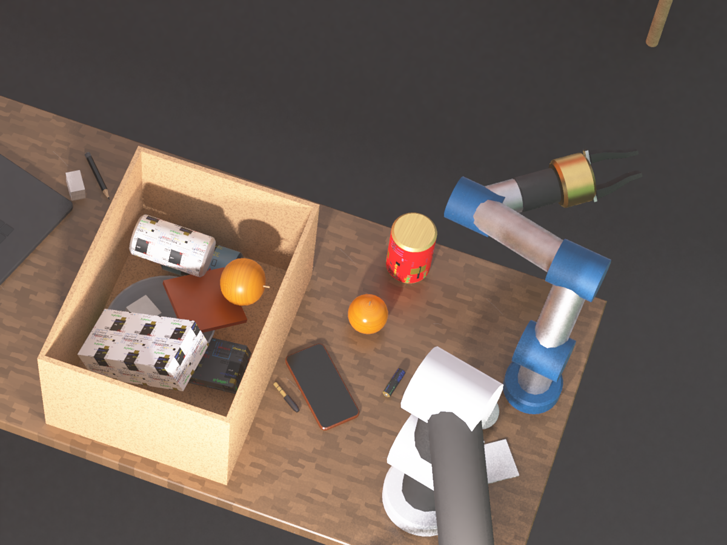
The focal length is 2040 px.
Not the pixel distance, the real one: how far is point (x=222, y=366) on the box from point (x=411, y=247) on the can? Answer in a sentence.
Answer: It comes to 0.36 meters.
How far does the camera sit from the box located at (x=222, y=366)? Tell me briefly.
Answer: 3.2 meters or so.
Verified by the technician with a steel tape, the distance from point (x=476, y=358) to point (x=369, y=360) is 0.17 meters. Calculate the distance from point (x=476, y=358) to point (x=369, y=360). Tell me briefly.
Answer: Using the given value, 0.17 meters.
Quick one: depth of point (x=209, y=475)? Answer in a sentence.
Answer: That's 3.09 meters.
